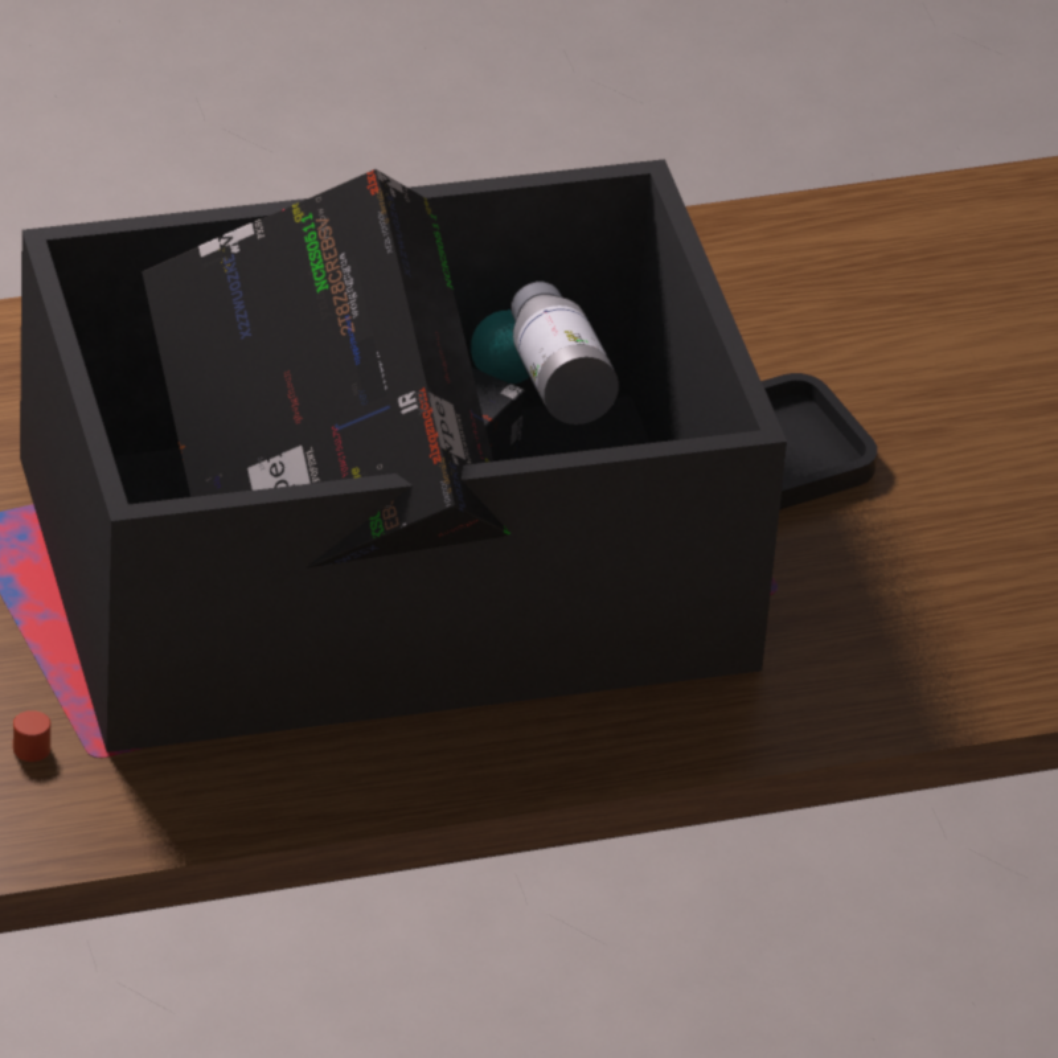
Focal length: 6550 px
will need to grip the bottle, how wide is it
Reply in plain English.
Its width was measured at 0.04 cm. That 0.04 cm doesn't fit this picture. I'd estimate 0.04 metres.
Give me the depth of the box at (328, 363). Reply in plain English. It's about 3.62 metres away.
